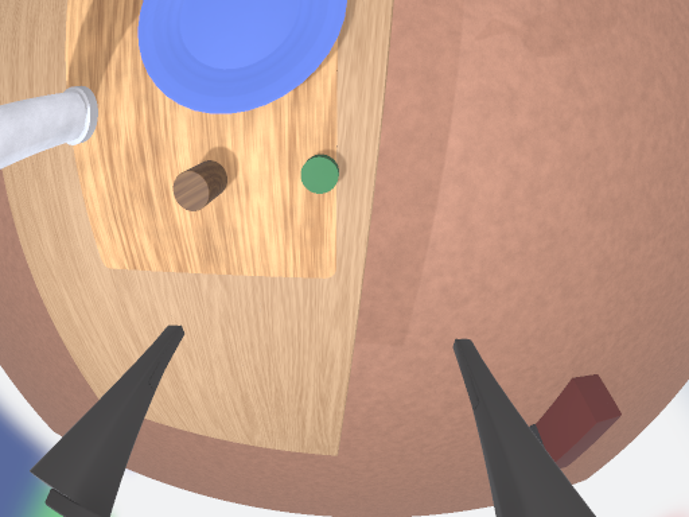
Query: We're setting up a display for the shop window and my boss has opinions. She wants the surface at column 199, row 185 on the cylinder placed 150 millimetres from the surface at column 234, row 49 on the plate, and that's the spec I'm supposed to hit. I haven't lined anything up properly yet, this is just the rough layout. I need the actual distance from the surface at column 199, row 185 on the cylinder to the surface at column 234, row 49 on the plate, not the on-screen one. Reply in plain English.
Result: Approximately 164 millimetres.
